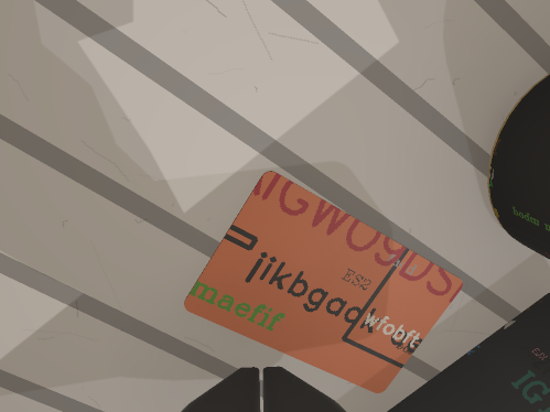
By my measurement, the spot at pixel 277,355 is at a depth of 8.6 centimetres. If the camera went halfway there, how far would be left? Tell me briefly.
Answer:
Going by the figure you gave, it's 4.3 centimetres.
